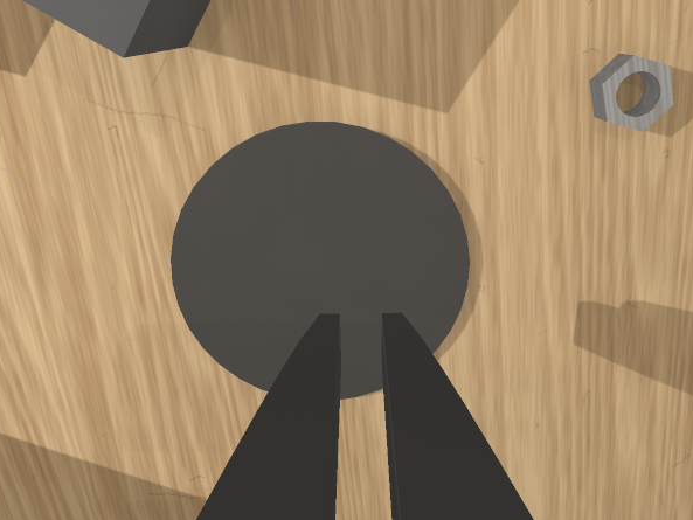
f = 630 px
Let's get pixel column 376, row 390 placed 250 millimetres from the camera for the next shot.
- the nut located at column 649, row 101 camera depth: 184 millimetres
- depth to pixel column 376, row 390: 219 millimetres
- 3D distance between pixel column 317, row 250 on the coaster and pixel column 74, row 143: 81 millimetres
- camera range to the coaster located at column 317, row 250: 200 millimetres
